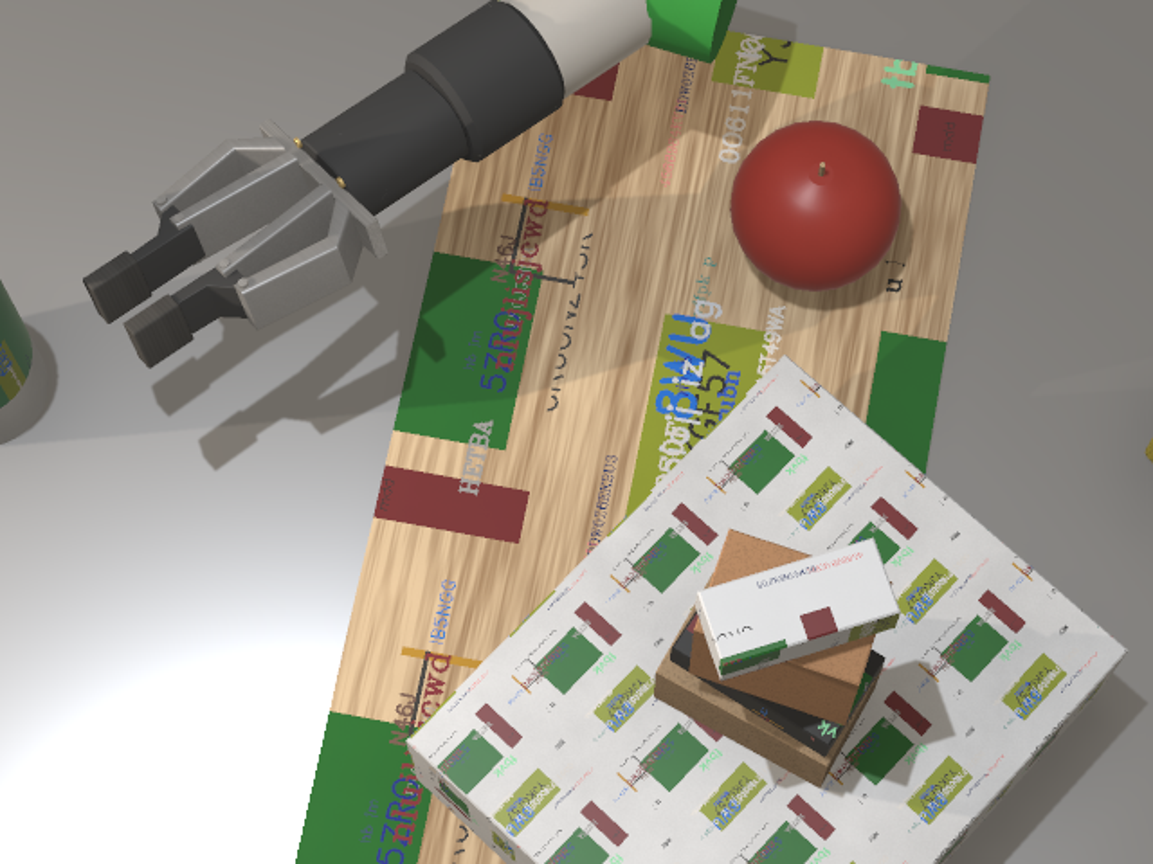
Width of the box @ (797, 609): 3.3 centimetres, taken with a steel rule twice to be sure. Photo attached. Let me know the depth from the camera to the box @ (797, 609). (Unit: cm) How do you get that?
Physical span ≈ 3.3 cm (as stated)
Edges: (784, 566), (811, 652)
Apparent span = sqrt((811 - 784)^2 + (652 - 566)^2) = 90 px
Focal length ≈ 2870 px
Distance = focal length * physical span / apparent span = 2870 * 3.3 / 90 = 105.2 cm
